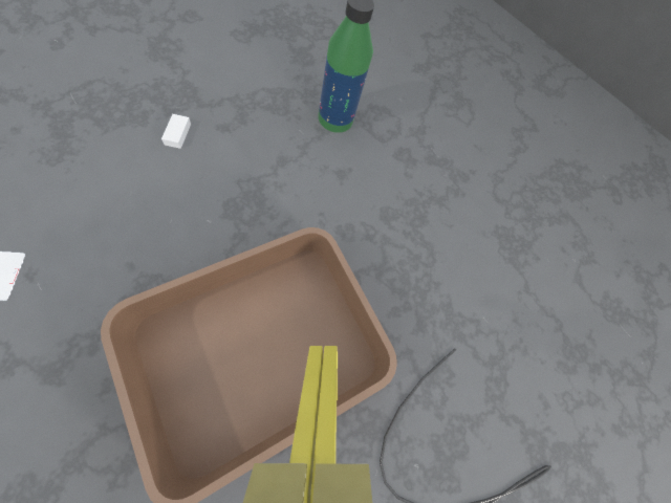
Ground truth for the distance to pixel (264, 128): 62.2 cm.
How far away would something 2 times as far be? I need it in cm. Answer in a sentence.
That would be 124.4 cm.
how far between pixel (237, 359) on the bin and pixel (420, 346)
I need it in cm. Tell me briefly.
Straight line: 29 cm.
